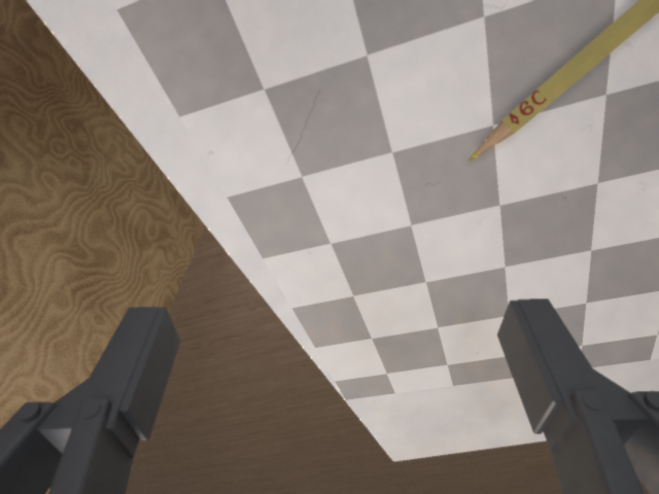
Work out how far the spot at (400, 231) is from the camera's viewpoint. I'd estimate 185mm.
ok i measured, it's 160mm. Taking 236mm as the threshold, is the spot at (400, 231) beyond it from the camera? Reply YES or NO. NO
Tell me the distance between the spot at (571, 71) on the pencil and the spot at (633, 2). 20mm
